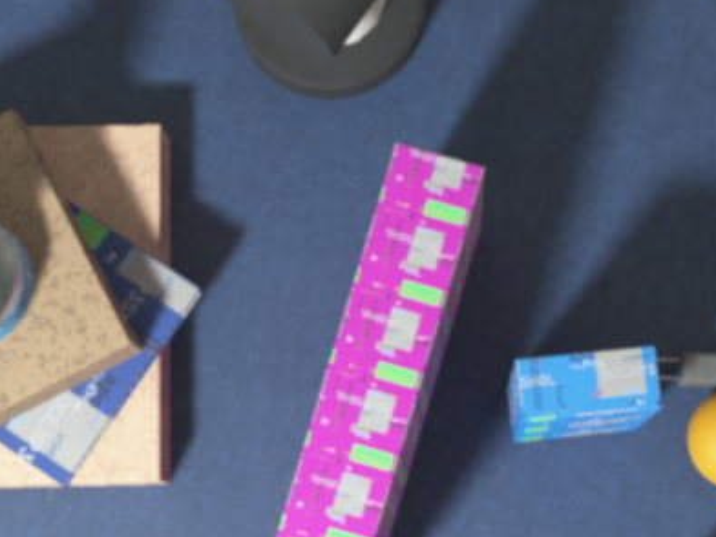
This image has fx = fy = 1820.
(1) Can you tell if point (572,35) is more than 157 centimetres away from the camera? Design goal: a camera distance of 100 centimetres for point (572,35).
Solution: Nope
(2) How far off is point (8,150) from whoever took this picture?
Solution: 120 centimetres
